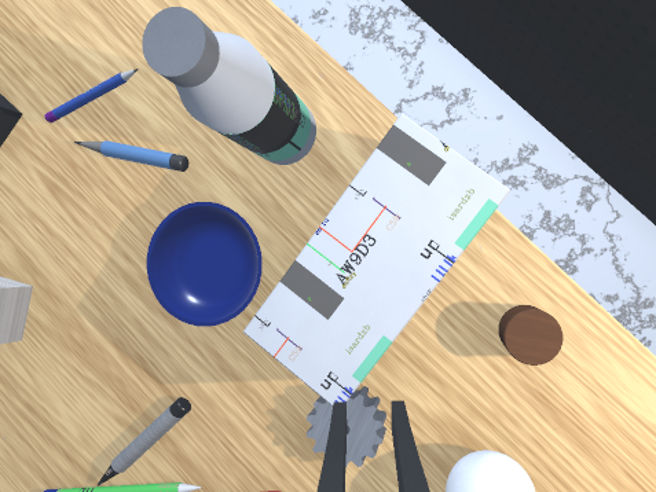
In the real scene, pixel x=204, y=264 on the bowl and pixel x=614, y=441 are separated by 312 millimetres, point to point.
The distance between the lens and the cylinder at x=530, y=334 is 275 millimetres.
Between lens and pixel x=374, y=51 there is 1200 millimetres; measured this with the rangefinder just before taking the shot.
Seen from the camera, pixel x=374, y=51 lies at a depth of 1200 millimetres.
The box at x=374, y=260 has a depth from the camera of 254 millimetres.
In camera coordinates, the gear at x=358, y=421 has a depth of 312 millimetres.
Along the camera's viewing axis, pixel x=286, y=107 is 284 millimetres out.
